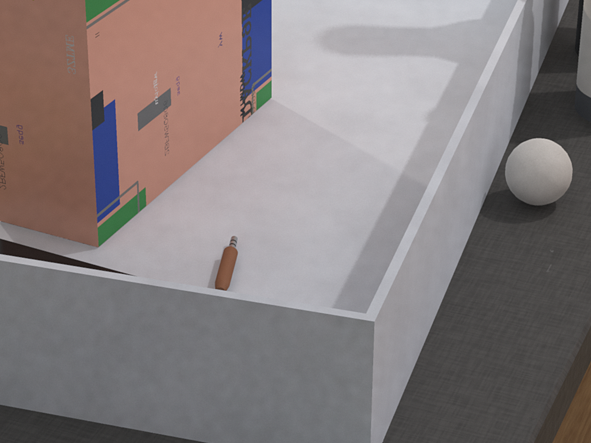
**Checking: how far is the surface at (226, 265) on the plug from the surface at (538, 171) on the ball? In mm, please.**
173 mm

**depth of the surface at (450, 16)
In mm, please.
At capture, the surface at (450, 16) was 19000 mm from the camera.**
I think there's been a mix-up: it looks like 1172 mm, not 19000 mm.

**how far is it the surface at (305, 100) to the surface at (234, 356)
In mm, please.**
334 mm

